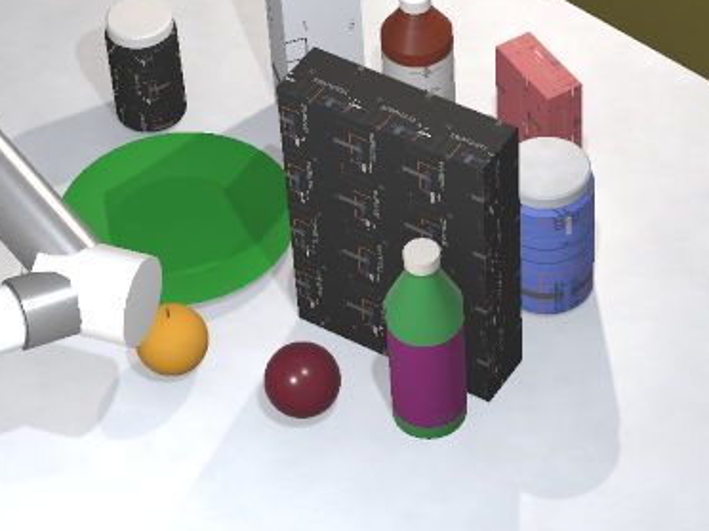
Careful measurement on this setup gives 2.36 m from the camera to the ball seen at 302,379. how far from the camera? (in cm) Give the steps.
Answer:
Distance = 236.0 cm, as given
No estimate is needed, so the answer is 236.0 cm.
